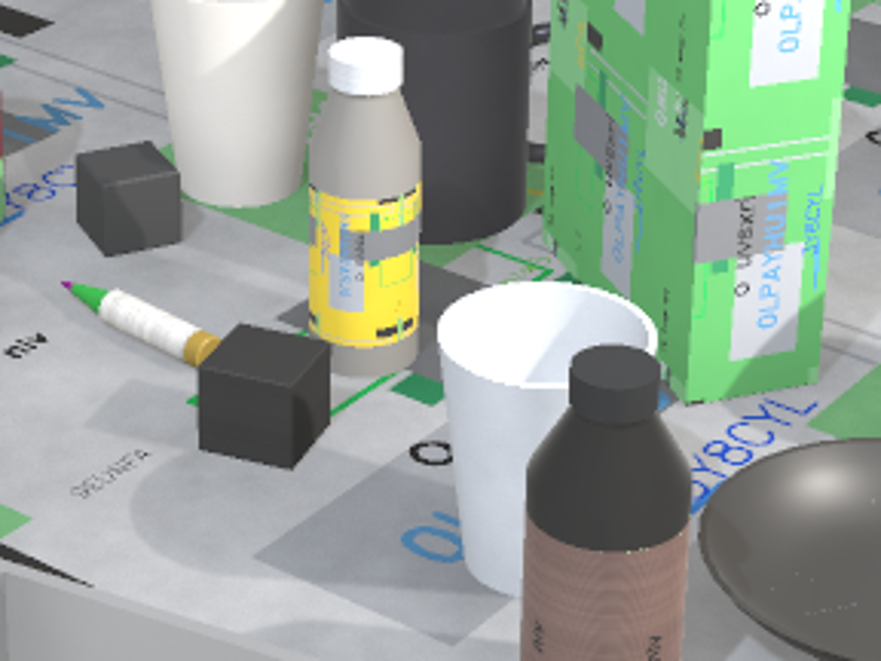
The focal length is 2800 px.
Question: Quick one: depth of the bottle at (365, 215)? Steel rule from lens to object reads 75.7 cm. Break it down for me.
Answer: Depth ≈ 75.7 cm (given)
Answer: 75.7 cm
